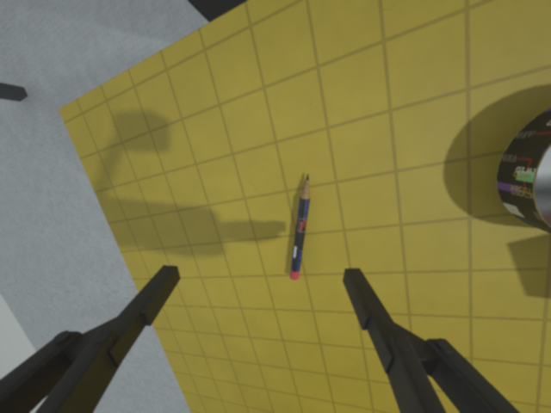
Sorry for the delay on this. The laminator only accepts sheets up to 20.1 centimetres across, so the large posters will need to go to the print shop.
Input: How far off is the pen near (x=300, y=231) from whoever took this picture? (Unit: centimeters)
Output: Its depth is about 17.1 centimetres.
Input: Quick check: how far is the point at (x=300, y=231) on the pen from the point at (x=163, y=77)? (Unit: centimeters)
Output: approx 19 centimetres
